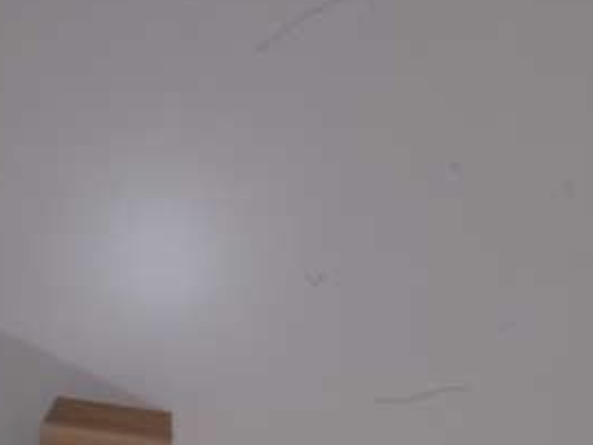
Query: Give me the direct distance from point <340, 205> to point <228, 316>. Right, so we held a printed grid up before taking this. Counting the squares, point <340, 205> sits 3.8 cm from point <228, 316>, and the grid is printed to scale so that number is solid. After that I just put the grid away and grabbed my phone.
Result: 3.8 cm.
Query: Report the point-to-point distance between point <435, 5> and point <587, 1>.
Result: Around 3.6 cm.
